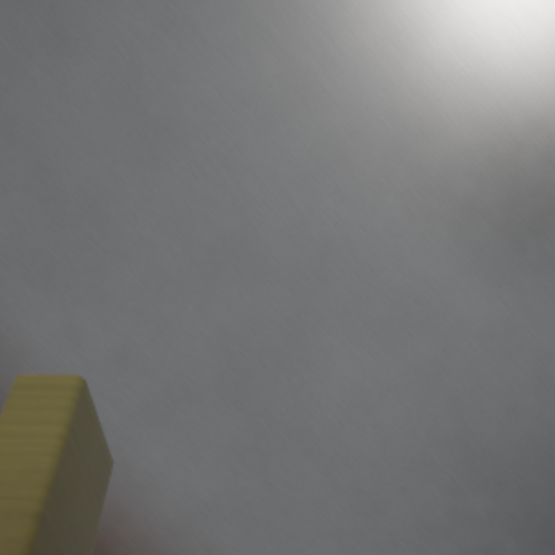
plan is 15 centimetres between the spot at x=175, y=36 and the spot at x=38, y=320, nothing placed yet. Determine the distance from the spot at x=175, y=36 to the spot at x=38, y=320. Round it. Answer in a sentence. It comes to 16 centimetres.
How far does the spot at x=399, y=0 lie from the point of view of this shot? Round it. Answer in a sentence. It's 31 centimetres away.
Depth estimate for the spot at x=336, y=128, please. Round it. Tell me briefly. Looks like 33 centimetres.
